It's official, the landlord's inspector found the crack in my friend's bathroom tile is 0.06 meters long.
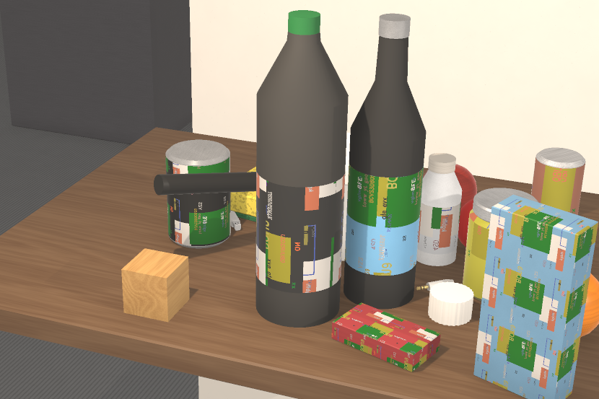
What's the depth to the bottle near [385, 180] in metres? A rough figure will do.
1.03
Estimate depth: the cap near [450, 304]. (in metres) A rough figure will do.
1.05
